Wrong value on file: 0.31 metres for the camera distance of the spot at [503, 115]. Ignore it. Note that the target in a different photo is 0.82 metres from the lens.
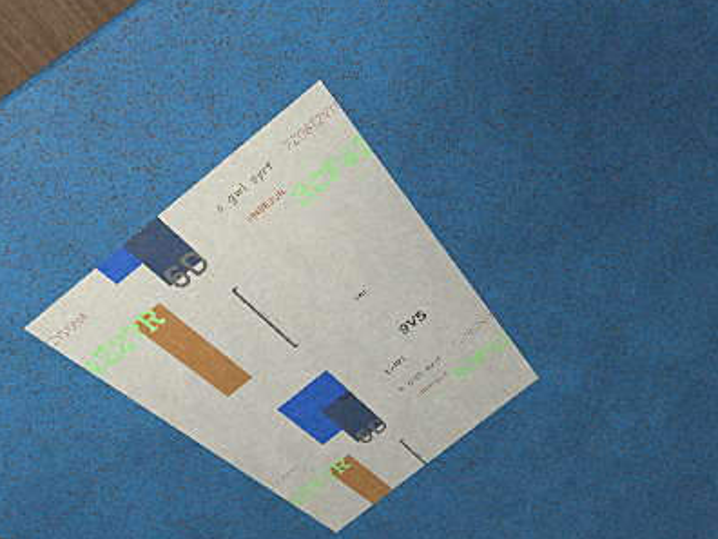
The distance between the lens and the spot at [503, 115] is 0.34 metres.
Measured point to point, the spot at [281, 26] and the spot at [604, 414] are 0.43 metres apart.
